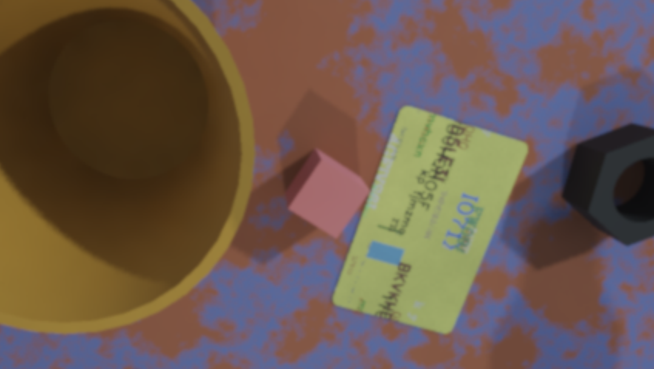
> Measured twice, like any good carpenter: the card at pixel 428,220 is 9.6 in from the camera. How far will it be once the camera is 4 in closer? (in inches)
5.6 in
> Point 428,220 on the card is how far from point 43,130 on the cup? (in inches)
5.9 in
